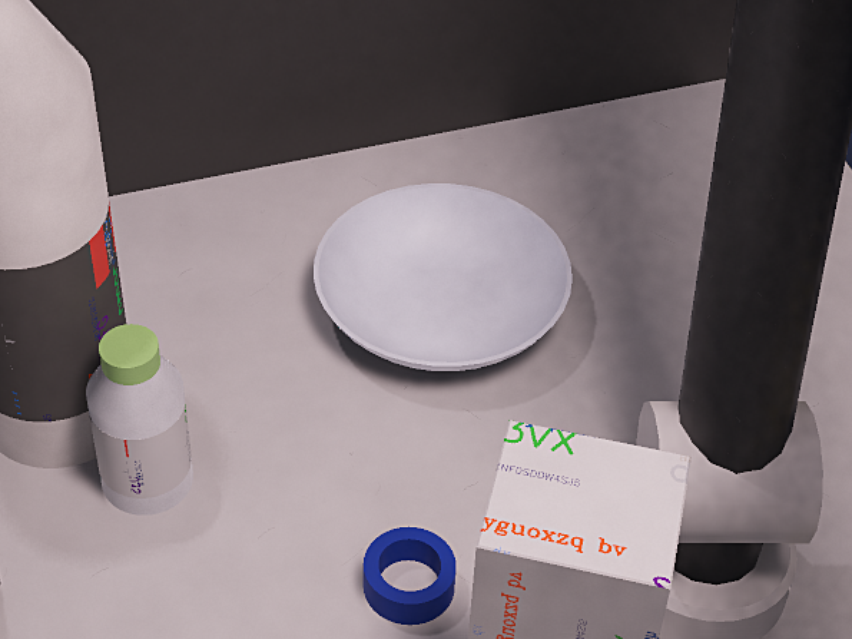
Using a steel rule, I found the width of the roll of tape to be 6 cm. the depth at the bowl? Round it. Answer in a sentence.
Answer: The camera is 133 cm from the bowl.
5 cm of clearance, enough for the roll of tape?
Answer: No
